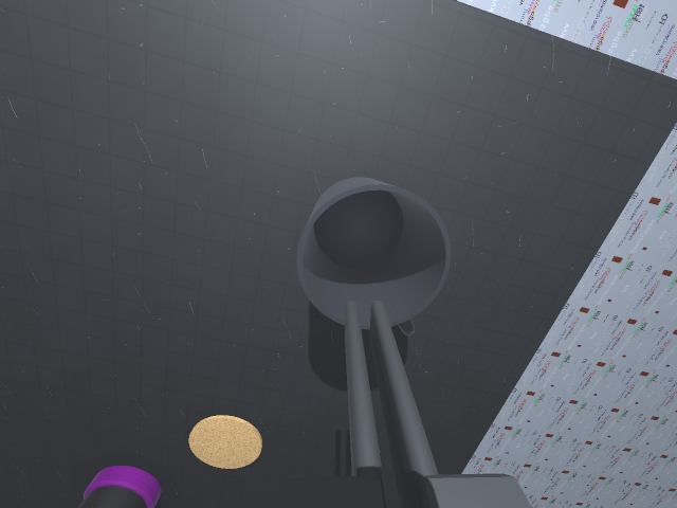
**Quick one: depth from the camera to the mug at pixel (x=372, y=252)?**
The mug at pixel (x=372, y=252) has a depth from the camera of 25.2 centimeters.

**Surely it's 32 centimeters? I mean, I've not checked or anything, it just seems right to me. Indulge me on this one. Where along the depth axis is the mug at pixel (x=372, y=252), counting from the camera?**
Along the camera's viewing axis, the mug at pixel (x=372, y=252) is 25.2 centimeters out.

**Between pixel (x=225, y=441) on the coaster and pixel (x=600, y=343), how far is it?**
The straight-line distance between pixel (x=225, y=441) on the coaster and pixel (x=600, y=343) is 168.2 centimeters.

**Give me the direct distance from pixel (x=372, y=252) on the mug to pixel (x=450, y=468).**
The direct distance between pixel (x=372, y=252) on the mug and pixel (x=450, y=468) works out to 34.9 centimeters.

